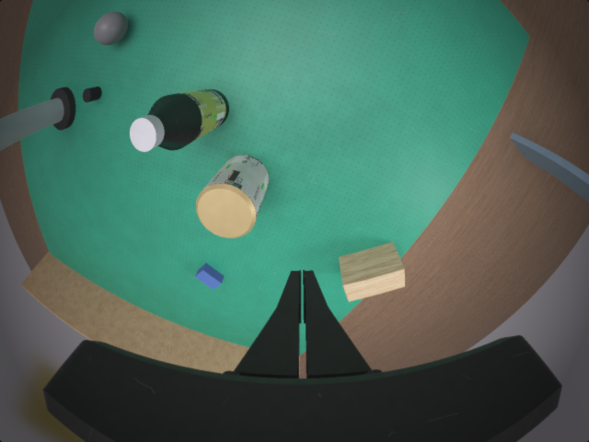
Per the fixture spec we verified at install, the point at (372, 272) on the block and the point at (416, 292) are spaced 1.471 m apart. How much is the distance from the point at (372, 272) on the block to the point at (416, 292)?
1.471 m
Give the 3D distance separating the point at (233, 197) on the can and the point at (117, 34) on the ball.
~0.242 m
